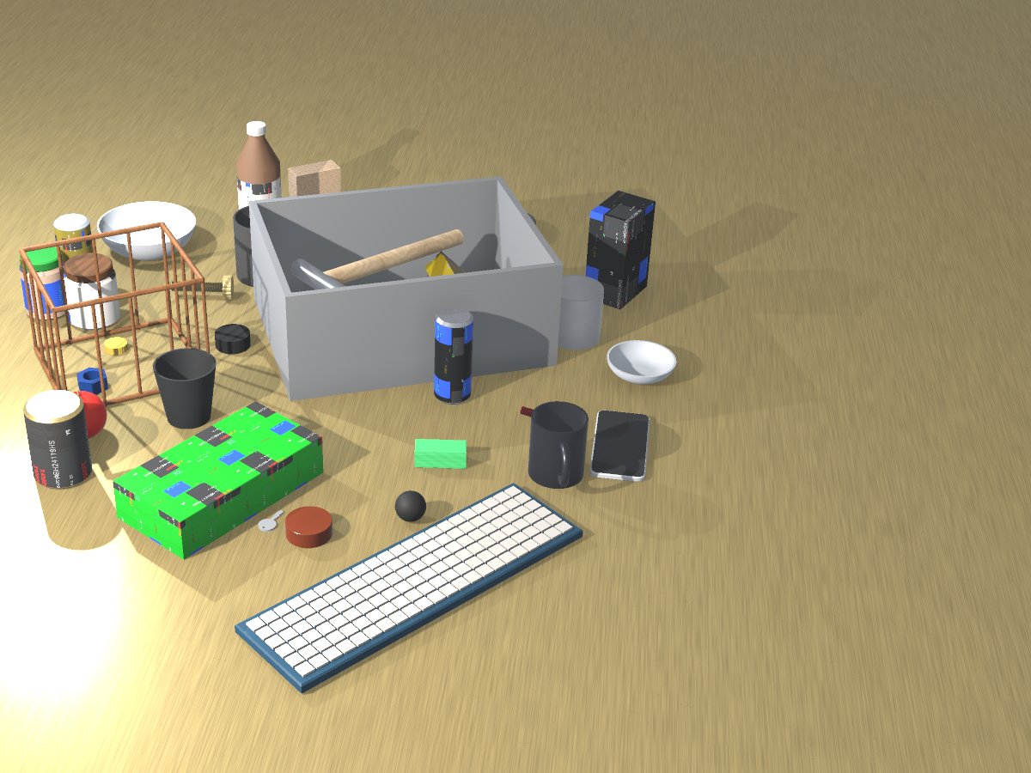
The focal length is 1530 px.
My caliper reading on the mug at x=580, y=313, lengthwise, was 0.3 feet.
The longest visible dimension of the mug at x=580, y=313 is 0.3 feet.
